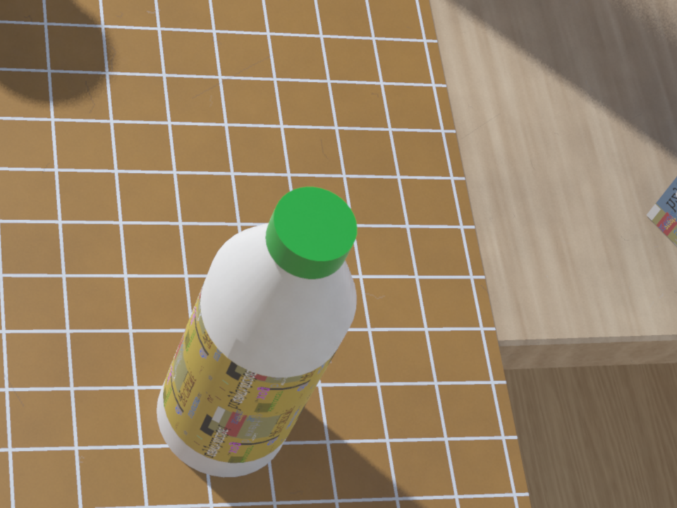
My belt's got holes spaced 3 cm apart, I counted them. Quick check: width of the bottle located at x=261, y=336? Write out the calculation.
Distance from the camera ≈ 65.2 cm
Endpoints: (197, 297), (329, 363)
Span in pixels = √((329 - 197)² + (363 - 297)²) = 148 px
Focal length ≈ 1760 px
Real span = distance from the camera · span in pixels / focal length = 65.2 · 148 / 1760 = 5.5 cm
